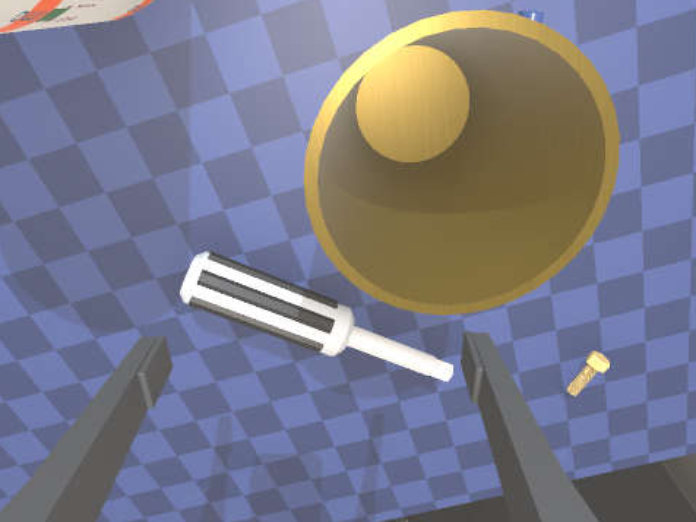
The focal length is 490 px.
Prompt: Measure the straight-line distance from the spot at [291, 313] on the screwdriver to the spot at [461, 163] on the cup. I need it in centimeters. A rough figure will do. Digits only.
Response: 9

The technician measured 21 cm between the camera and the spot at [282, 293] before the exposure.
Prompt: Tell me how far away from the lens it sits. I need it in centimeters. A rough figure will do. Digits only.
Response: 21

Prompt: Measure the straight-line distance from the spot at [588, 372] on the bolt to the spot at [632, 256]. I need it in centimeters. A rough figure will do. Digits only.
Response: 6

